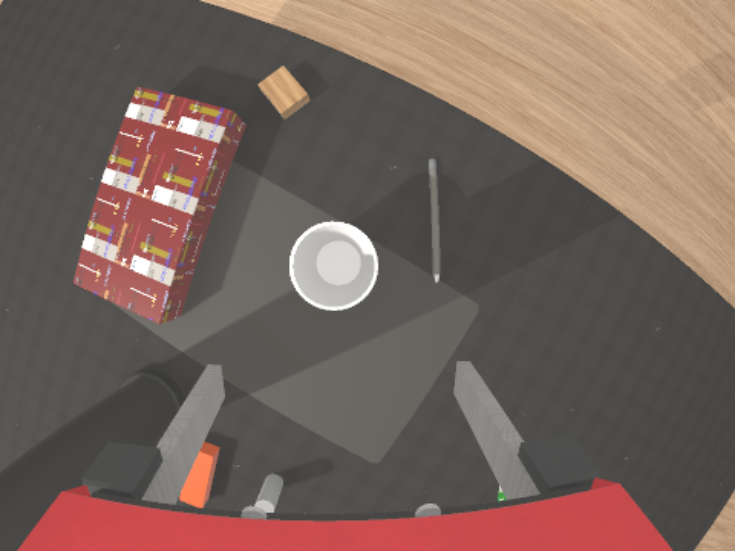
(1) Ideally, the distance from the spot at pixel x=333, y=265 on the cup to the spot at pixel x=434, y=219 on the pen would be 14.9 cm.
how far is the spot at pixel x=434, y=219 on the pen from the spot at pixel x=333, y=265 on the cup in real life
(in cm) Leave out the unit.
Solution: 11.6
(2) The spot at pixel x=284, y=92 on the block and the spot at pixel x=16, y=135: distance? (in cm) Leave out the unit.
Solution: 40.4
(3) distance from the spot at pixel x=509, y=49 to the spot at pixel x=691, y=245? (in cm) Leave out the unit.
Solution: 98.3
